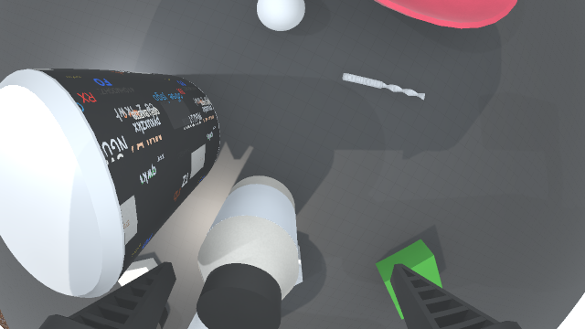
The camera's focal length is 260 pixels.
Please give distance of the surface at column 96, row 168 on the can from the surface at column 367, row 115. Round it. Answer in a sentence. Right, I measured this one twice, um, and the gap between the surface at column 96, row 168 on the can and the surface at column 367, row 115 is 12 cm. The distance from the surface at column 96, row 168 on the can to the surface at column 367, row 115 is 12 cm.
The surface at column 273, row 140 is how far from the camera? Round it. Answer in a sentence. In camera coordinates, the surface at column 273, row 140 has a depth of 13 cm.
